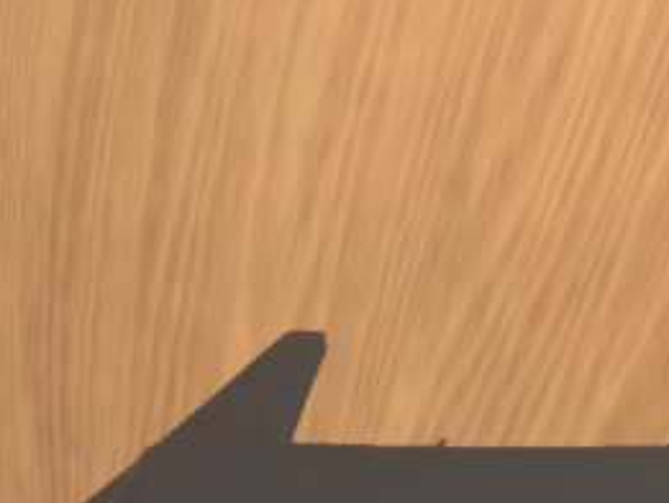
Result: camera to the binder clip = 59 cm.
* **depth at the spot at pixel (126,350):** 56.2 cm.
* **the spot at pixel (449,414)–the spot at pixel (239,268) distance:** 14.1 cm.
